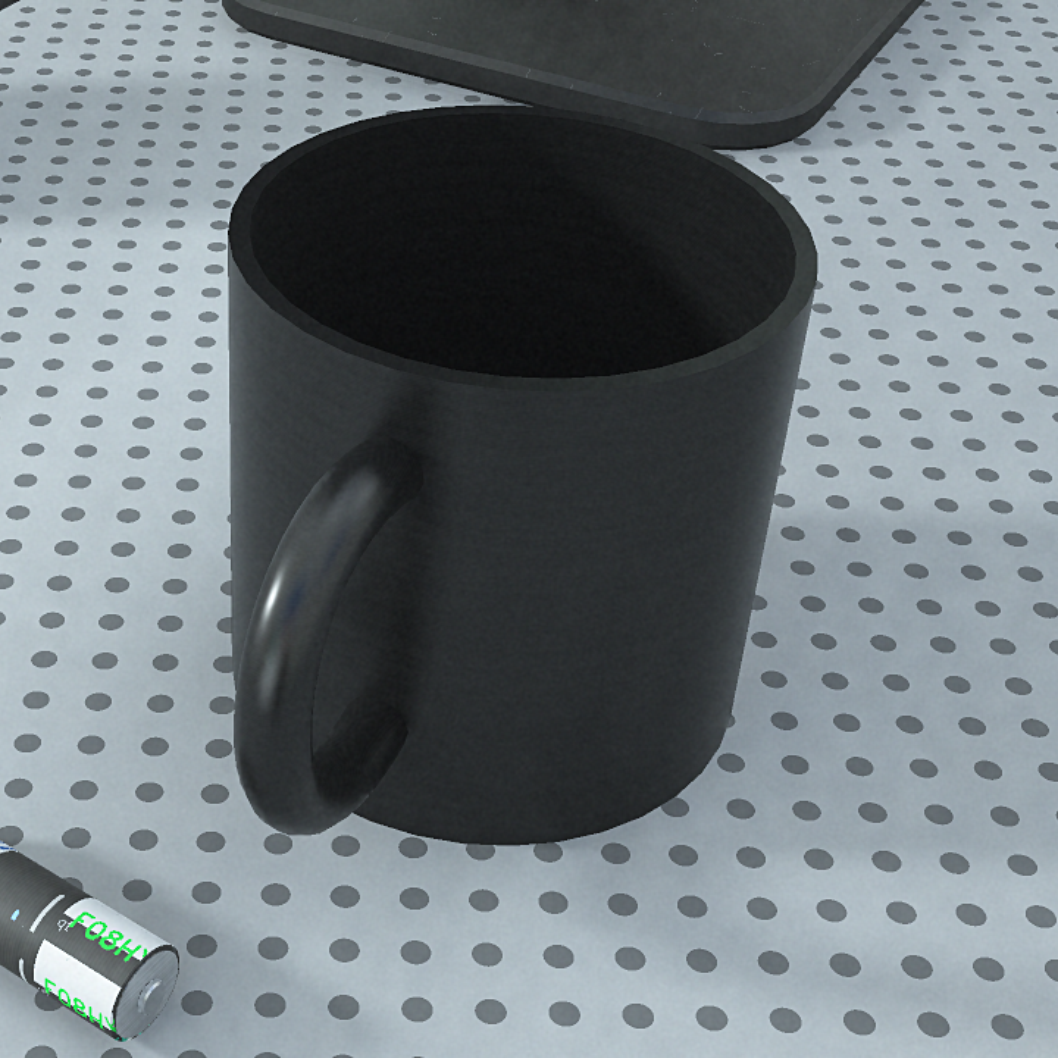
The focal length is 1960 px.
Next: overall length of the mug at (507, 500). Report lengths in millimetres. 115 millimetres
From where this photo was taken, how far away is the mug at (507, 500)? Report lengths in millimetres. 255 millimetres
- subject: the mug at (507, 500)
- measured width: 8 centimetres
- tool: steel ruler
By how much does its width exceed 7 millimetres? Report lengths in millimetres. 73 millimetres
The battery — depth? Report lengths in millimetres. 271 millimetres
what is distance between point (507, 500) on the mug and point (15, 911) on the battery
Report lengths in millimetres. 88 millimetres
